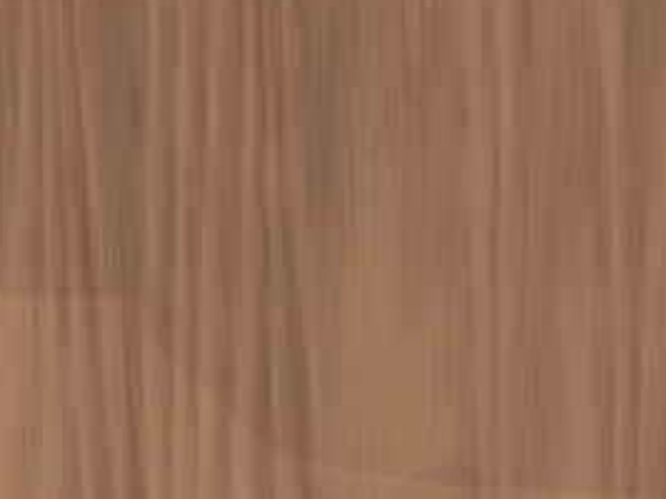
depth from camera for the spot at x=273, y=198 In camera coordinates, the spot at x=273, y=198 has a depth of 8.7 inches.
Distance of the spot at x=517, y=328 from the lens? The camera sees the spot at x=517, y=328 at a depth of 8.7 inches.
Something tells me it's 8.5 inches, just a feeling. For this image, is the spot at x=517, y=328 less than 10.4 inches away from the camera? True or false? true
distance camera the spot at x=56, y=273 The distance between the lens and the spot at x=56, y=273 is 8.8 inches.
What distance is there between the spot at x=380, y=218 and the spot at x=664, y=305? A straight line from the spot at x=380, y=218 to the spot at x=664, y=305 would be 1.8 inches long.
